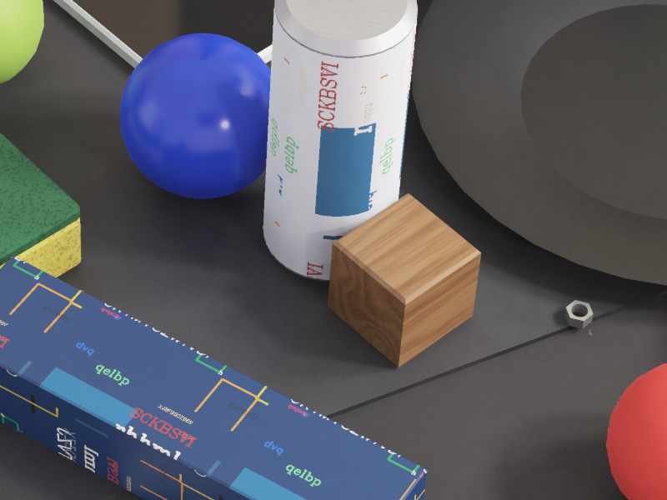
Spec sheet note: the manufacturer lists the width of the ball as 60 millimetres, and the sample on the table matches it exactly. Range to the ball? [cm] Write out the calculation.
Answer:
Actual span = 6.0 cm (your figure)
Opposite edges: (120, 112), (268, 119)
Span in the image = √((268 - 120)² + (119 - 112)²) = 148 px
Focal length ≈ 2780 px
Depth = focal length × actual span / span in the image = 2780 × 6.0 / 148 = 112.7 cm
